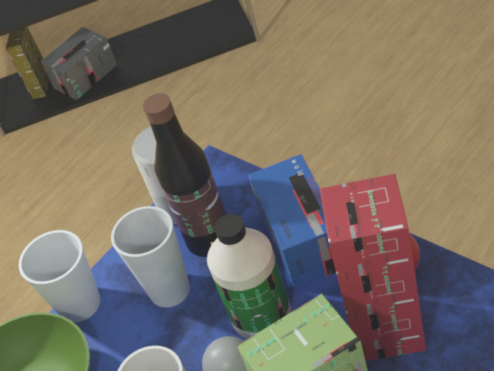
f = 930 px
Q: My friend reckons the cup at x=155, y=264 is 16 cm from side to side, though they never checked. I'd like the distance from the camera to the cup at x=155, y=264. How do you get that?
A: True span ≈ 6.2 cm
Edge pixels: (132, 273), (177, 240)
Span in the image = √((177 - 132)² + (273 - 240)²) = 56 px
Distance = focal length × true span / span in the image = 930 × 6.2 / 56 = 103.0 cm
